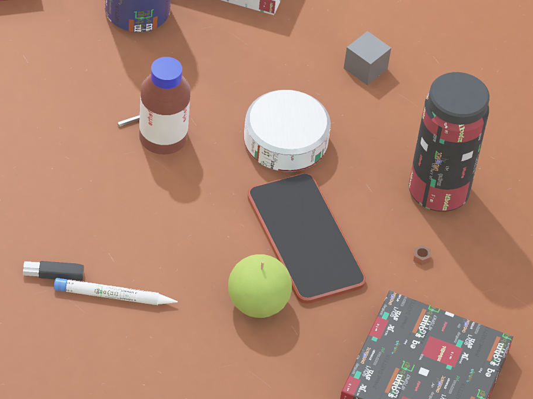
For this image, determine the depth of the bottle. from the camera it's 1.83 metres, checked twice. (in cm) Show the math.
Depth = 183.0 cm (from the question)
So the depth is 183.0 cm.
